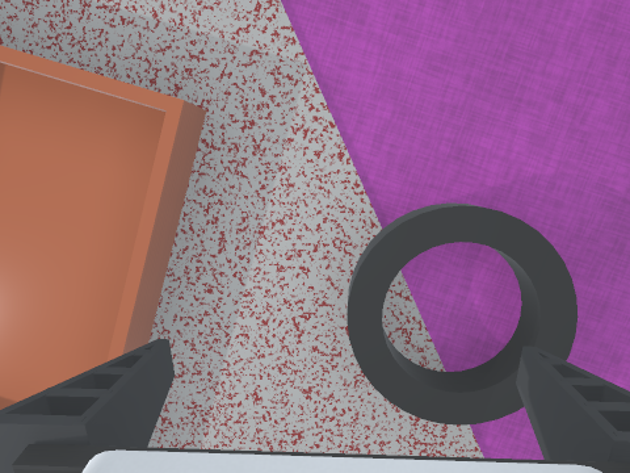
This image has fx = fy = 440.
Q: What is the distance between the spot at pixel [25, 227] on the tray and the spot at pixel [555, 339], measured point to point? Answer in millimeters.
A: Estimated: 286 mm.
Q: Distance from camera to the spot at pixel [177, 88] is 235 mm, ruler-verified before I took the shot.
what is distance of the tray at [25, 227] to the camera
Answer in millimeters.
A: 249 mm.
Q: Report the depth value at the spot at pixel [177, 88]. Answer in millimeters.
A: From what you told me, 235 mm.
